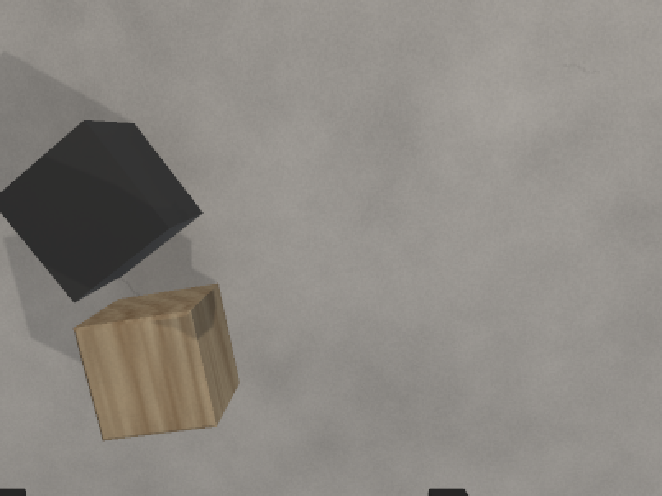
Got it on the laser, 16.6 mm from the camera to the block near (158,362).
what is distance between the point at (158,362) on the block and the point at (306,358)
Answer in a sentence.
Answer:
I'd say 5.2 cm.
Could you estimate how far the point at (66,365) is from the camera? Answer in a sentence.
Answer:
The point at (66,365) sits about 20.4 cm away.
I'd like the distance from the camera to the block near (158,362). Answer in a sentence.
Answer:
16.6 mm can't be right. It looks like about 16.6 cm.
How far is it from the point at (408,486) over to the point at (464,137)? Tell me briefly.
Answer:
11.6 cm
